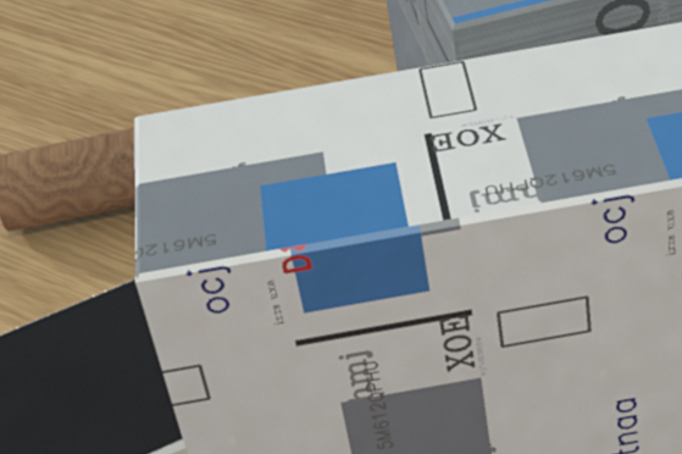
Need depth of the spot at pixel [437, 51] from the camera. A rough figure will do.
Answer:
33 cm
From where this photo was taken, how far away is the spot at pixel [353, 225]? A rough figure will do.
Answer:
25 cm
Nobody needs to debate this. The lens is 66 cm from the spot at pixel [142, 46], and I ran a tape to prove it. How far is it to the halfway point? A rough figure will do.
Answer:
33 cm
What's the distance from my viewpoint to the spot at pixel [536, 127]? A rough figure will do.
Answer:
26 cm
